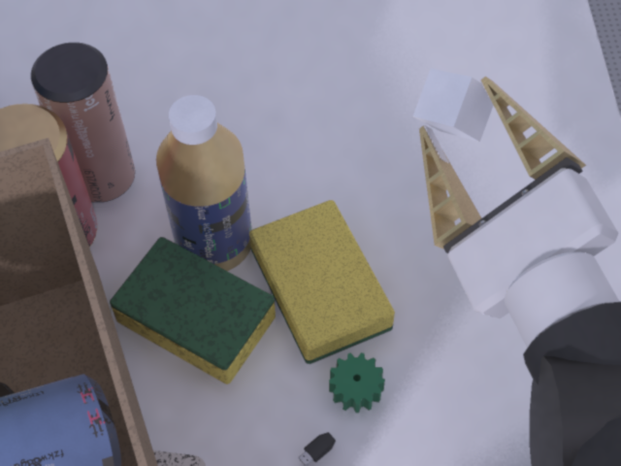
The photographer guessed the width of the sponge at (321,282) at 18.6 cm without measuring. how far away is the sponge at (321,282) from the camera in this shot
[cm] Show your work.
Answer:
Actual span ≈ 7.1 cm
Edge pixels: (276, 301), (365, 259)
Span in pixels = √((365 − 276)² + (301 − 259)²) = 98 px
Focal length ≈ 1070 px
Distance from the camera = focal length × actual span / span in pixels = 1070 × 7.1 / 98 = 77.5 cm
